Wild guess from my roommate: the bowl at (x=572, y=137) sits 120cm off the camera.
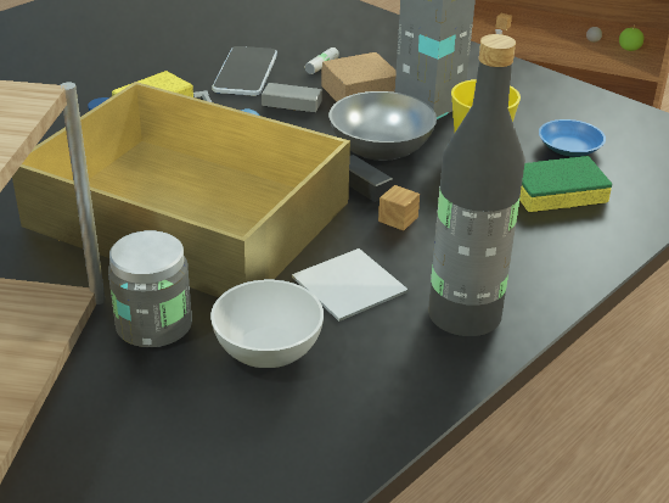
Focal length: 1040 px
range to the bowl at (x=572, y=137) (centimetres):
137.4
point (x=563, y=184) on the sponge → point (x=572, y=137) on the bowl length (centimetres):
16.5
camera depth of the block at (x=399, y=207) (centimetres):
118
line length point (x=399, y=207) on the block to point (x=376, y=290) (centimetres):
12.7
